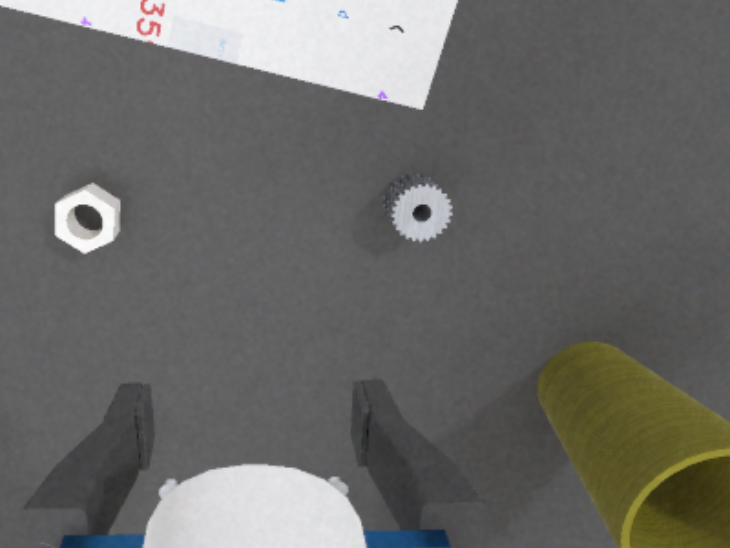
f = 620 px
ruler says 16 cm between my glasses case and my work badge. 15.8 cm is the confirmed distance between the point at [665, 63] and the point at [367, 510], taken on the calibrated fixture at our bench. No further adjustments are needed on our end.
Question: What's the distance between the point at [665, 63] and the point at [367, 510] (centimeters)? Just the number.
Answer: 15.8

